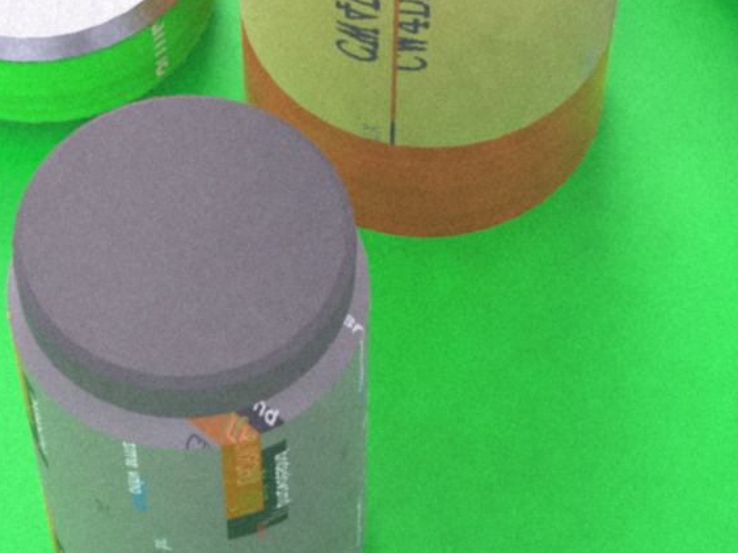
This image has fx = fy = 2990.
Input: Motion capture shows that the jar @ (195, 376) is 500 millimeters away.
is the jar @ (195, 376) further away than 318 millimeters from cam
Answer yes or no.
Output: Yes
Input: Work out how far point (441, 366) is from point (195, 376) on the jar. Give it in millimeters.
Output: 147 millimeters
